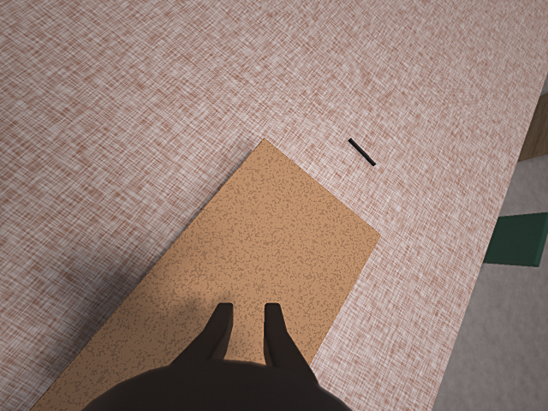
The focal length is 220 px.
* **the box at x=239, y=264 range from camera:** 6.9 inches
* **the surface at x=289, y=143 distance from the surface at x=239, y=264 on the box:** 5.3 inches
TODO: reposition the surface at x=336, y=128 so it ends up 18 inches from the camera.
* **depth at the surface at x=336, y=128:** 10.1 inches
